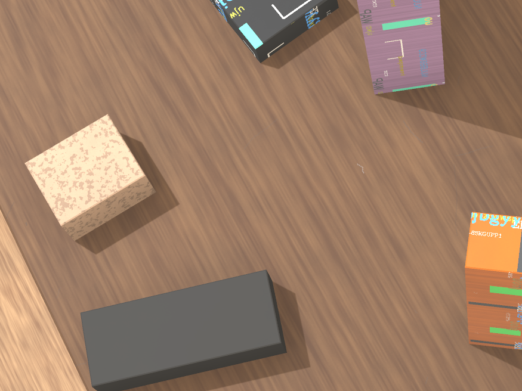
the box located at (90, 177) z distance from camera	1082mm
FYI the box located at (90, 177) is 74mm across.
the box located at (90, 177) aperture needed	74mm
